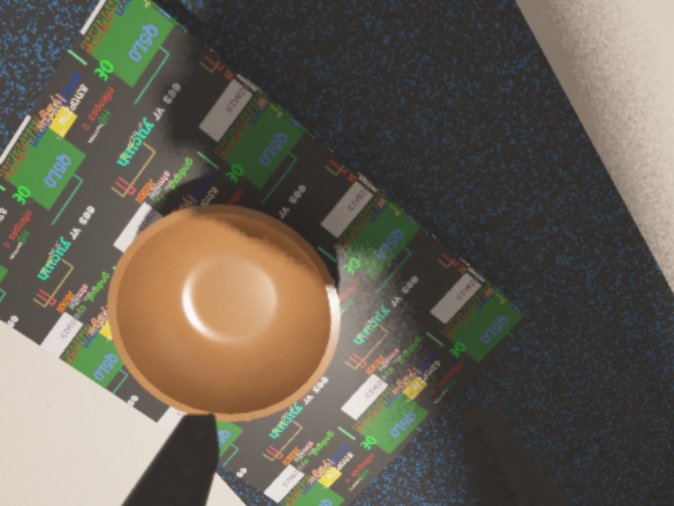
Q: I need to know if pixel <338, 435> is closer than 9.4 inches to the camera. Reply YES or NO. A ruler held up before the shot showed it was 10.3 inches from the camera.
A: NO
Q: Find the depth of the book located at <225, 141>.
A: Depth: 8.7 inches.
